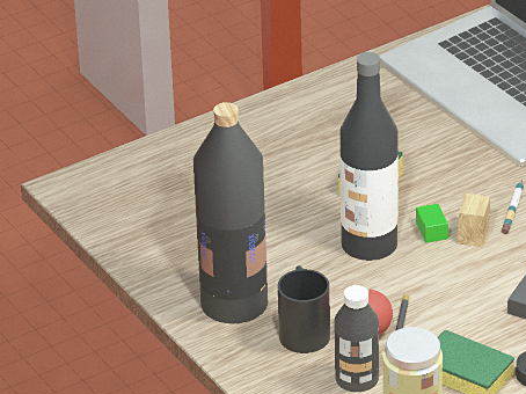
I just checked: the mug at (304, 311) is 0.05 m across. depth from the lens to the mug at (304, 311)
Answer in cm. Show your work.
Real span ≈ 5.0 cm (your figure)
Edge pixels: (278, 309), (329, 309)
Span in the image = 329 - 278 = 51 px
Focal length ≈ 2980 px
Depth = focal length * real span / span in the image = 2980 * 5.0 / 51 = 292.2 cm
